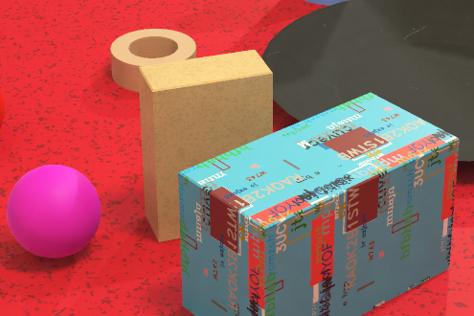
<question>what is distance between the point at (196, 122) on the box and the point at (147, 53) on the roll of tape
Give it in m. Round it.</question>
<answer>0.22 m</answer>
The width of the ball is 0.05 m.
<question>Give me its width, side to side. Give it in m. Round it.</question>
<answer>0.05 m</answer>
